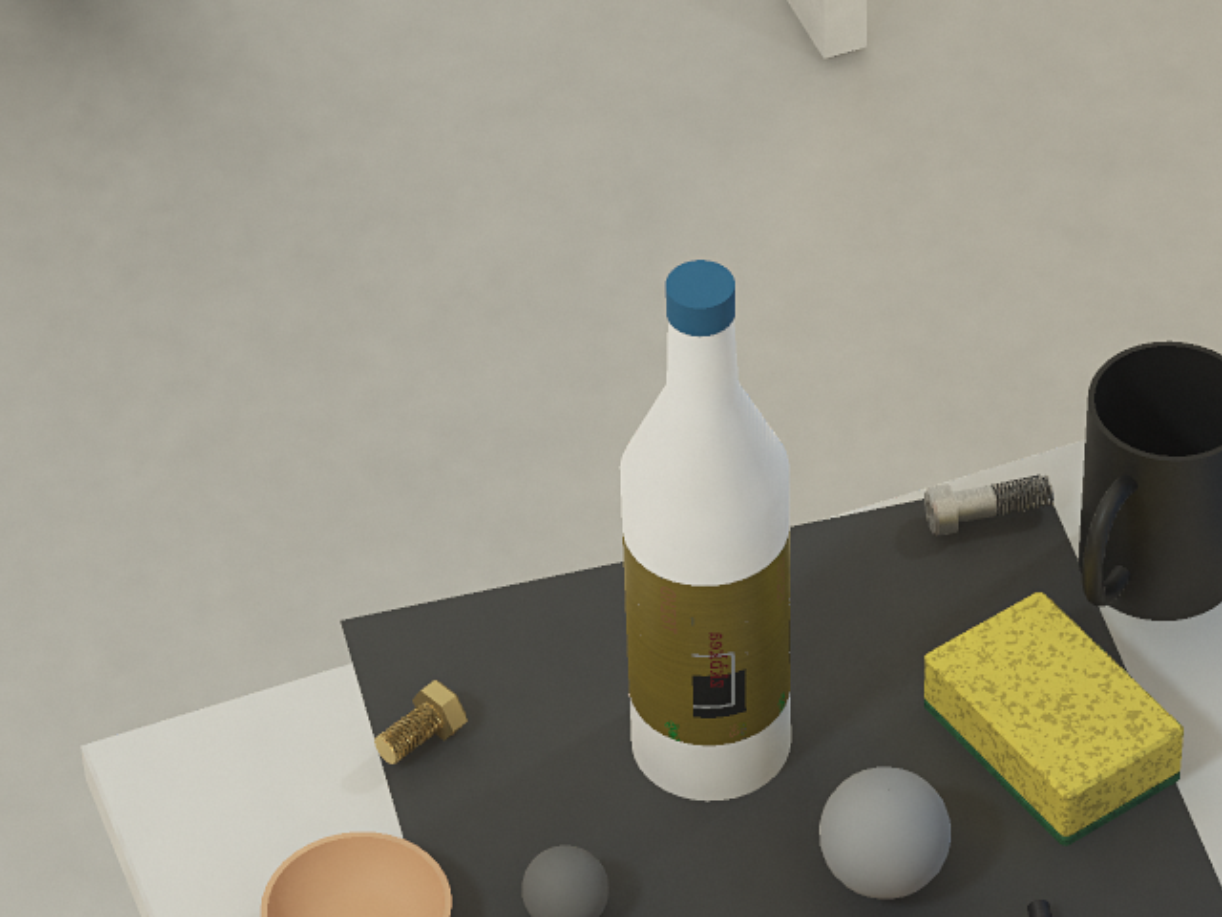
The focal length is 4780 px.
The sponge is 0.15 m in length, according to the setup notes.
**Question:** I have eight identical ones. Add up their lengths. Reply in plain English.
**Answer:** That comes to 1.2 m.

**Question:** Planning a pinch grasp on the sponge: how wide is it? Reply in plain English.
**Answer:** The span of the sponge from edge to edge is 0.1 m.

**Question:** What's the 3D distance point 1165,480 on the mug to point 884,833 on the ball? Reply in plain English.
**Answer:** From point 1165,480 on the mug to point 884,833 on the ball it is 0.29 m.

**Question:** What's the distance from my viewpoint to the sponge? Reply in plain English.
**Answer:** The distance from the camera to the sponge is 2.9 m.

